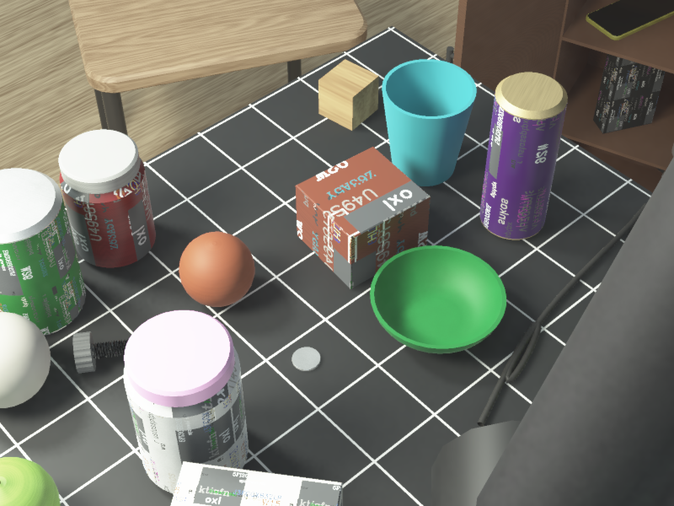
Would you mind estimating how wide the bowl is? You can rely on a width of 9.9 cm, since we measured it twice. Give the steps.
Actual span ≈ 9.9 cm (given)
No estimate is needed, so the answer is 9.9 cm.
